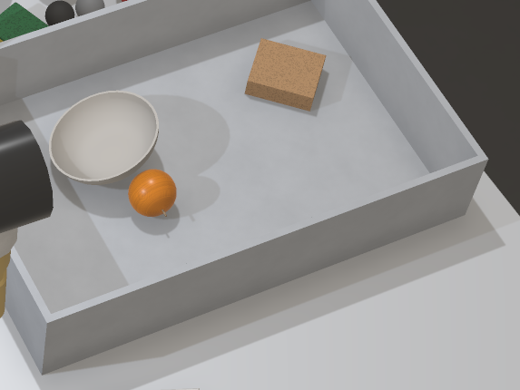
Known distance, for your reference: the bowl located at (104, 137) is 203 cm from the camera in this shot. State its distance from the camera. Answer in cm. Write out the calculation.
Depth = 203.0 cm (as stated)
No estimate is needed, so the answer is 203.0 cm.
